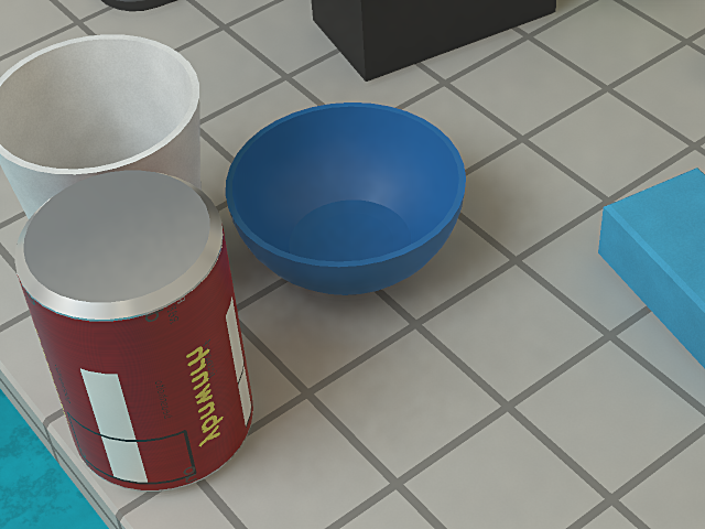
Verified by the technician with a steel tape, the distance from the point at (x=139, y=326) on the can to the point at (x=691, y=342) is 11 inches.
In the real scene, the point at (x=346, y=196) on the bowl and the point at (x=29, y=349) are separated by 7.5 inches, point to point.
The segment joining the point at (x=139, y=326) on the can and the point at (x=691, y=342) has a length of 11 inches.
